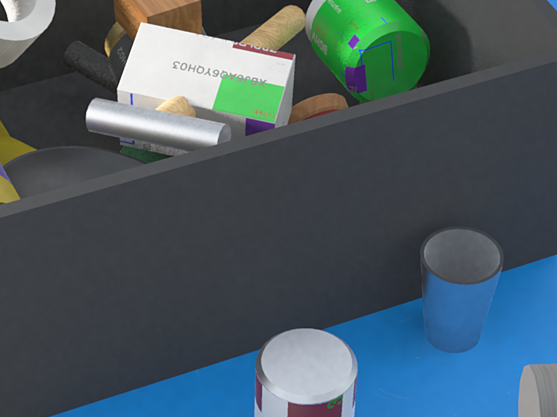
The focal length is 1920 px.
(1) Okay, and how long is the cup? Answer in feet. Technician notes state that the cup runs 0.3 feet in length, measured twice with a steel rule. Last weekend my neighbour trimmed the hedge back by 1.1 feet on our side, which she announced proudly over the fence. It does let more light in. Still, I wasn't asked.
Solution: 0.3 feet
